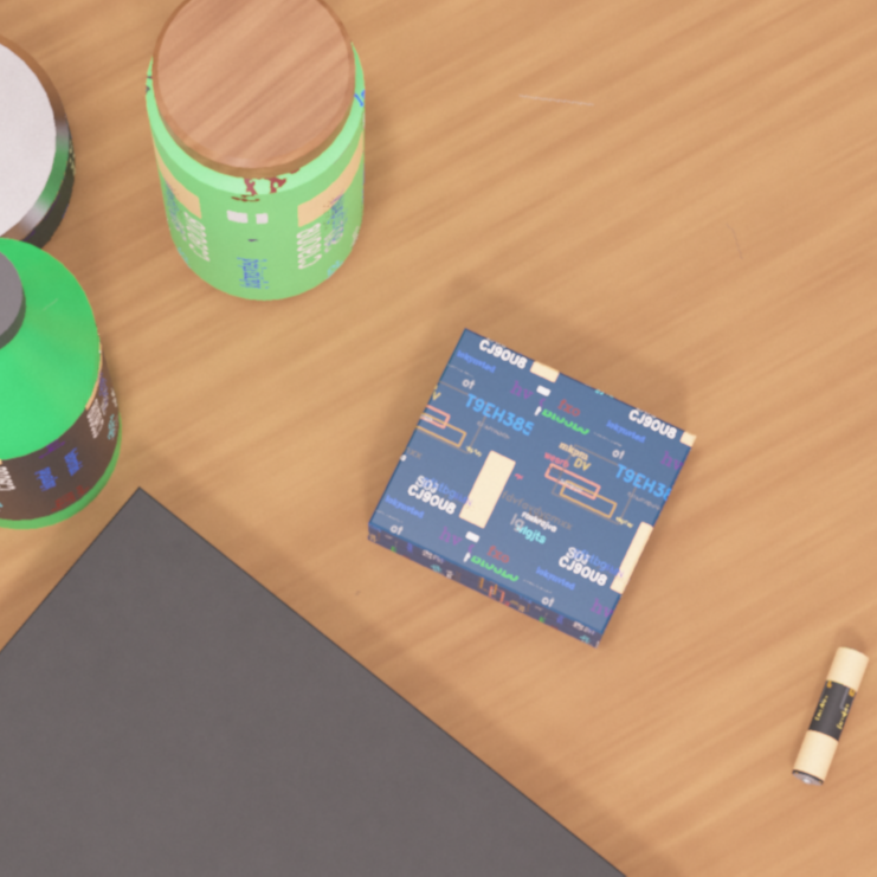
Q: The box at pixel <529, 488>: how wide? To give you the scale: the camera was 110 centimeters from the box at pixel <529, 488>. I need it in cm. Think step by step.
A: Distance from the camera: about 110.0 cm (your figure)
Edges: (414, 432), (647, 542)
Span in pixels = sqrt((647 - 414)^2 + (542 - 432)^2) = 258 px
Focal length: about 3500 px
Physical span = distance from the camera * span in pixels / focal length = 110.0 * 258 / 3500 = 8.1 cm
